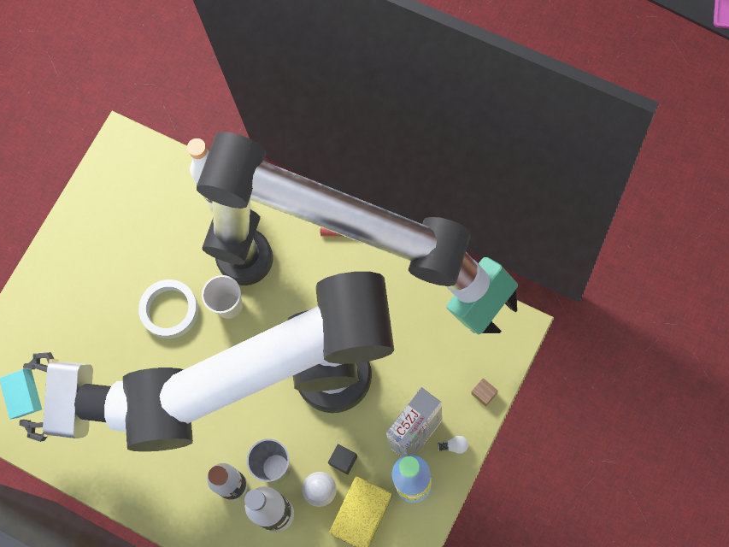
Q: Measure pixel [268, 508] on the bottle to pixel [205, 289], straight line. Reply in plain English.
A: About 0.42 m, straight-line.
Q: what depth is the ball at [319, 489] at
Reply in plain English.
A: That's 1.92 m.
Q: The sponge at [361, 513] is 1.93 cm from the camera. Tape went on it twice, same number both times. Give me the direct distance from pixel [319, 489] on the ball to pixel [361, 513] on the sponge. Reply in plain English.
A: Roughly 0.08 m in a straight line.
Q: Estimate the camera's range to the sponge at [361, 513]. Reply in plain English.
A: Roughly 1.93 m. The 1.93 cm figure must have the wrong number or unit.
